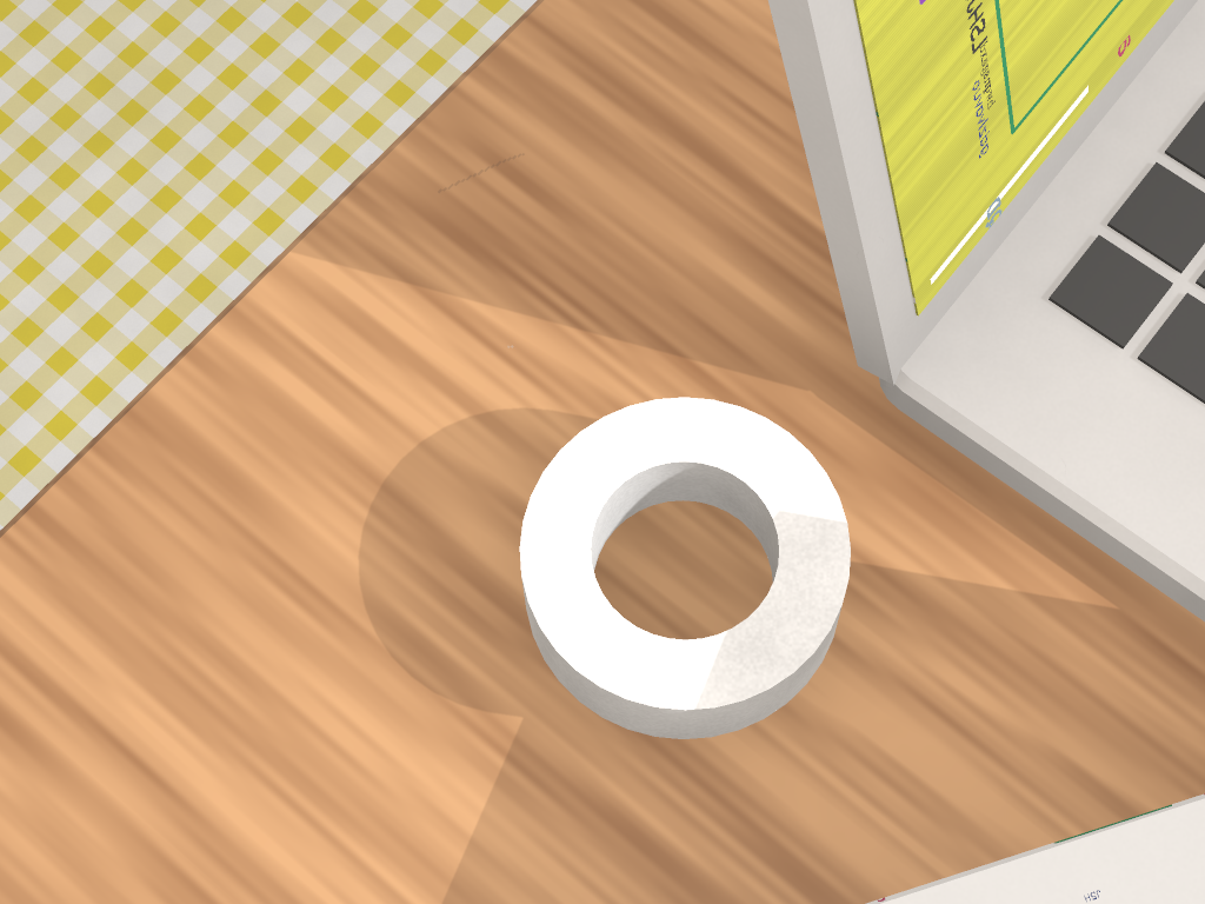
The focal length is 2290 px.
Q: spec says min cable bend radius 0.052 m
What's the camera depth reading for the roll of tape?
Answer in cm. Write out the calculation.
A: Physical size ≈ 5.5 cm
Edge pixels: (521, 567), (849, 567)
Apparent size = 849 − 521 = 328 px
Distance = focal length × physical size / apparent size = 2290 × 5.5 / 328 = 38.4 cm
